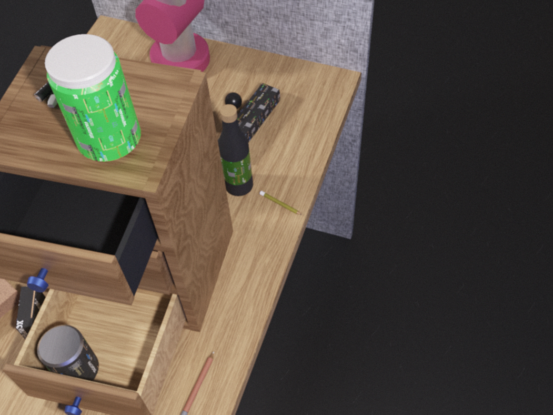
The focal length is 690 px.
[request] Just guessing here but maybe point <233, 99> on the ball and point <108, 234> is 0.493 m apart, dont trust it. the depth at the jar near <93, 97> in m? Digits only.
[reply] 0.843
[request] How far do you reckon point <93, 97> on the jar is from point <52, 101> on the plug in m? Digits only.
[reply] 0.191
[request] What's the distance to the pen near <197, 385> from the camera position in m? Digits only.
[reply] 1.213
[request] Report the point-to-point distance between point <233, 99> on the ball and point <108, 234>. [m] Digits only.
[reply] 0.601
